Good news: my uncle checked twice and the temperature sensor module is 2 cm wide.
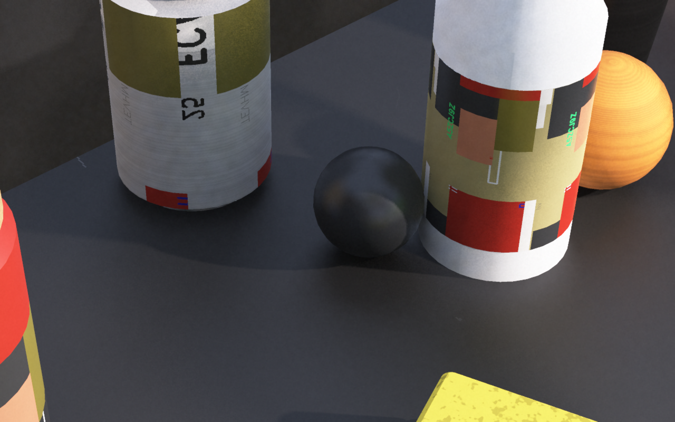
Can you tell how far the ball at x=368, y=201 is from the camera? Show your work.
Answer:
Actual span ≈ 4.2 cm
Edges: (313, 201), (424, 201)
Span in the image = 424 - 313 = 111 px
Focal length ≈ 1330 px
Depth = focal length × actual span / span in the image = 1330 × 4.2 / 111 = 50.3 cm
